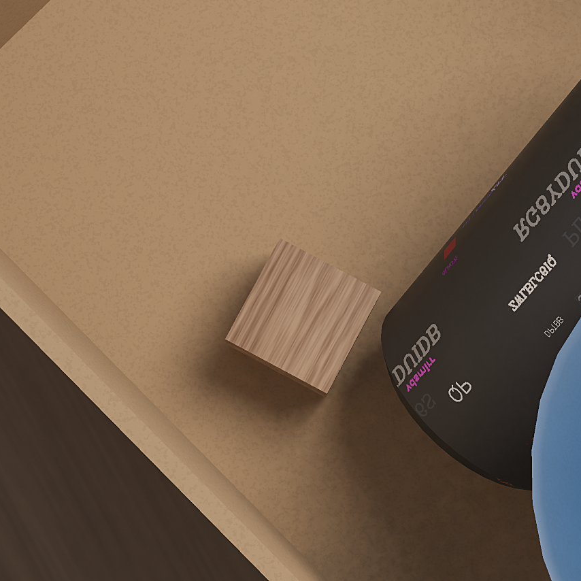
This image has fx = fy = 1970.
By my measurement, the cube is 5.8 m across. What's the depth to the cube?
roughly 0.636 m
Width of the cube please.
About 0.037 m, going by the photo. Is 5.8 m a typo?
